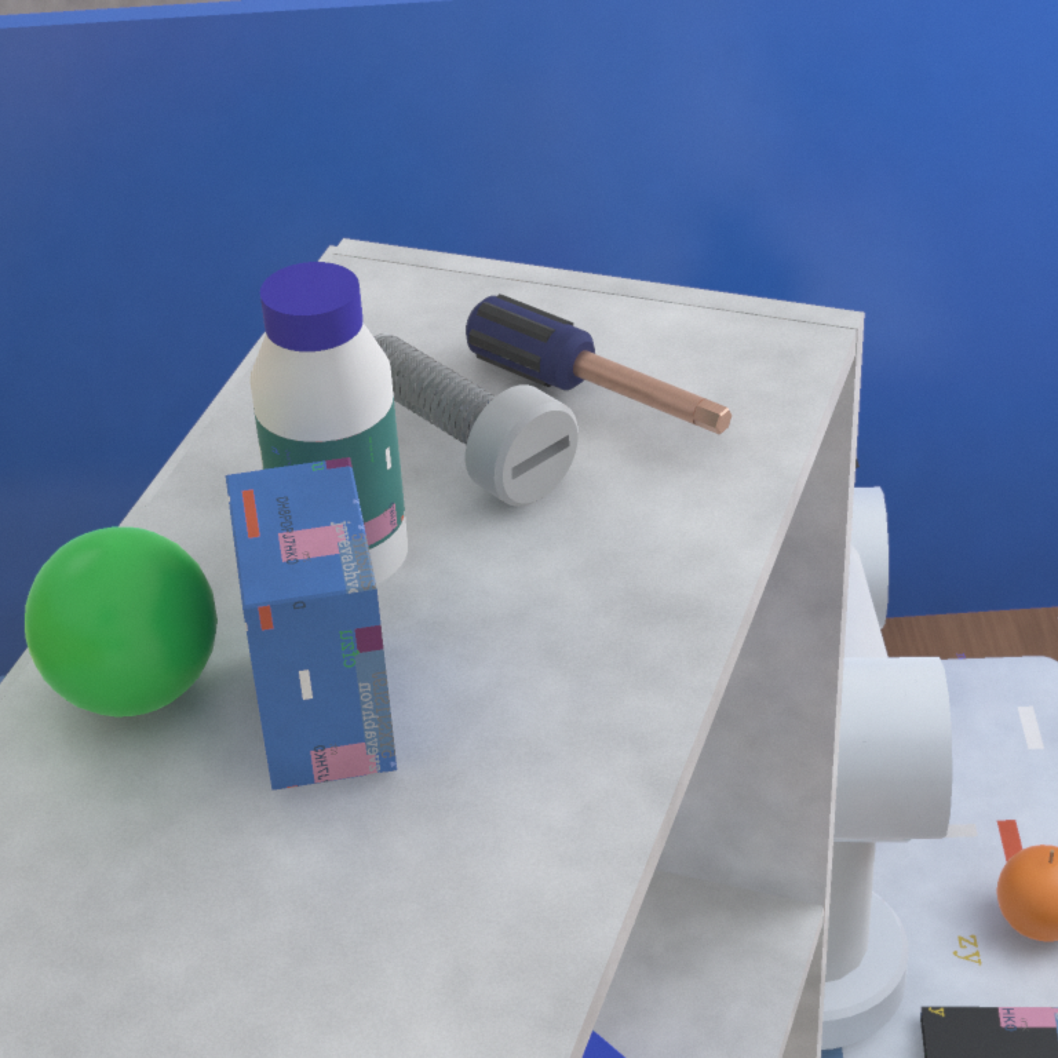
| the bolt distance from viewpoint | 0.73 m |
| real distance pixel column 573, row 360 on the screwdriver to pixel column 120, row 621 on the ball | 0.22 m |
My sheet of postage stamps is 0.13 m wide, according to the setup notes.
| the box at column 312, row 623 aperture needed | 0.04 m |
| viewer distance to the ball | 0.65 m |
